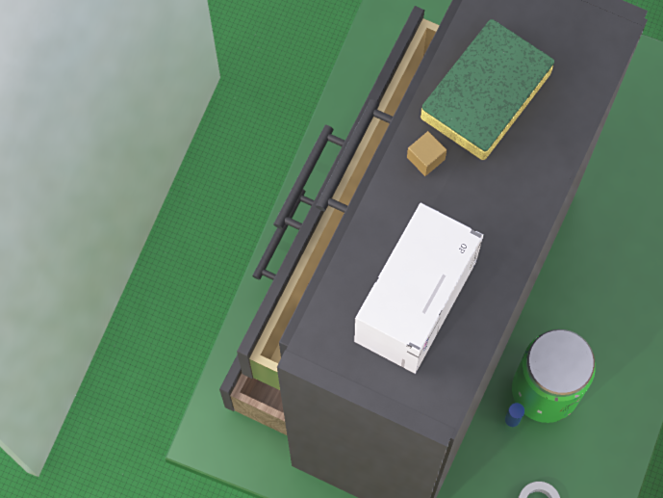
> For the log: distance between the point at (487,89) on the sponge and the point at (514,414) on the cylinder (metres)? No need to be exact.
About 0.5 m.
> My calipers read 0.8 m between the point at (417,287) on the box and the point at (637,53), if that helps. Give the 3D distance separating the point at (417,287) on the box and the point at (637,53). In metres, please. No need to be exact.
0.8 m.
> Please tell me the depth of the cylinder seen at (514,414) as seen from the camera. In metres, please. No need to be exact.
About 1.8 m.
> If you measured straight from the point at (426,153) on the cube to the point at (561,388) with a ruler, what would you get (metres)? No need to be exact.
About 0.4 m.
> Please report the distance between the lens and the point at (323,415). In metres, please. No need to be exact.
About 1.5 m.
